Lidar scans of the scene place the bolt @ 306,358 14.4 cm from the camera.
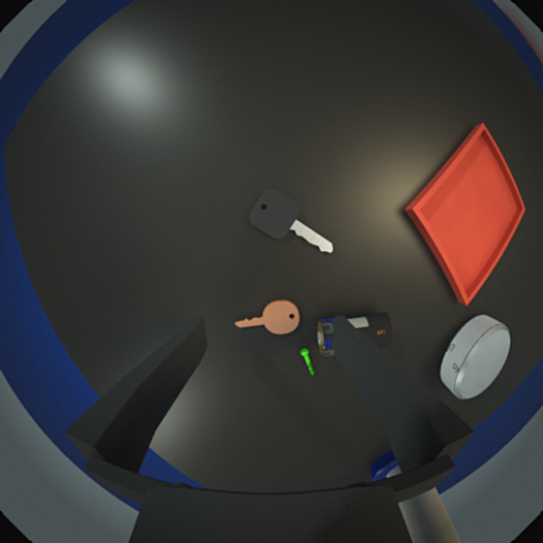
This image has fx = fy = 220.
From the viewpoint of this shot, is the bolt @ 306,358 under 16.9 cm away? yep
